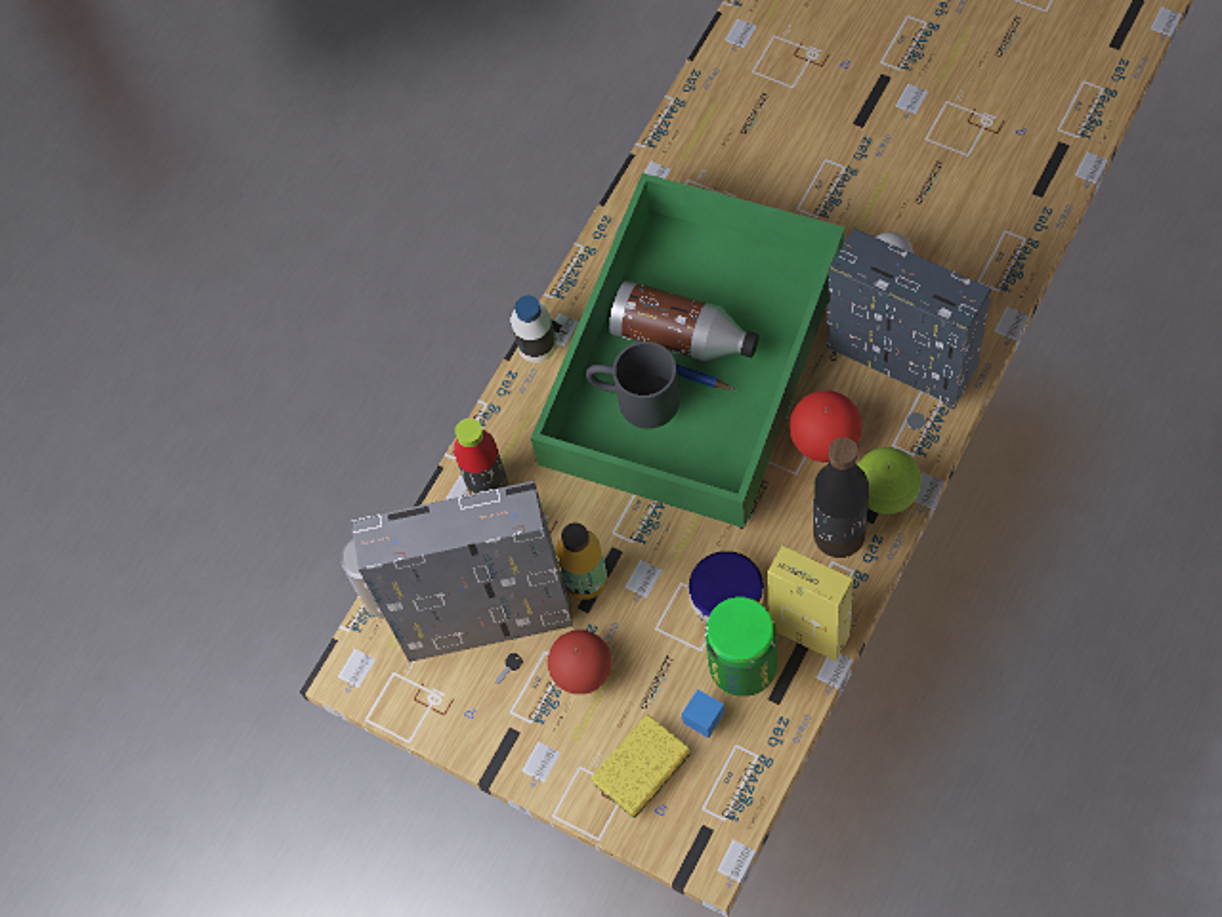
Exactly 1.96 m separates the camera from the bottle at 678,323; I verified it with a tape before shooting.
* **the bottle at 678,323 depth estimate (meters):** 1.96
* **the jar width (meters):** 0.06
